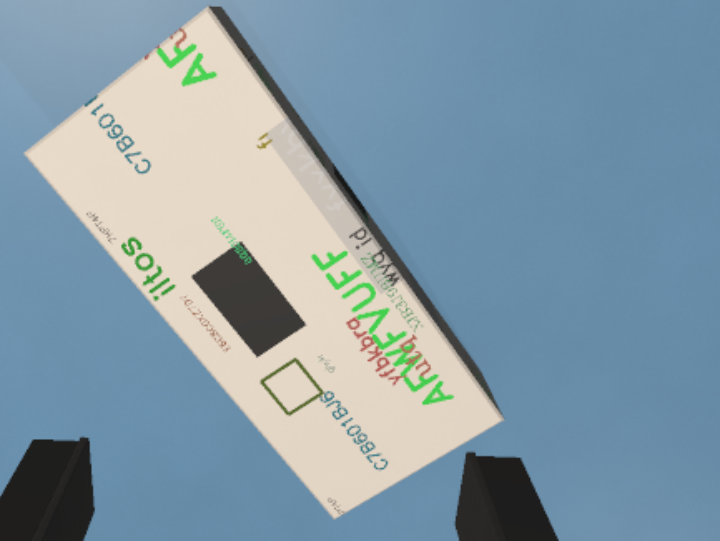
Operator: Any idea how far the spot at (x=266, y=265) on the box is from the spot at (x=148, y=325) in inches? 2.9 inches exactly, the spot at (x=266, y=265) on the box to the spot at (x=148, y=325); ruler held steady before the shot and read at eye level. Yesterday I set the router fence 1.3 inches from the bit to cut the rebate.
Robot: 2.9 inches
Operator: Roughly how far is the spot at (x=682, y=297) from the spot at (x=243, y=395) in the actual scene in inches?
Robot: 6.8 inches
